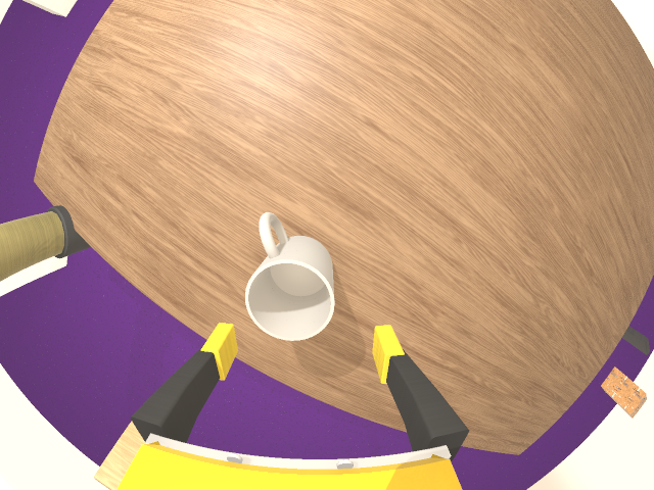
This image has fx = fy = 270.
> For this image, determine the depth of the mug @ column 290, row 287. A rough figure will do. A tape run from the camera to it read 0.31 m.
0.31 m
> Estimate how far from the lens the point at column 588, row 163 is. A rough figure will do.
about 0.27 m
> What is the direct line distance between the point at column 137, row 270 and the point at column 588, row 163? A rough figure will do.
about 0.72 m
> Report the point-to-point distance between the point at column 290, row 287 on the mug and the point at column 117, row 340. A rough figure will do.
about 1.51 m
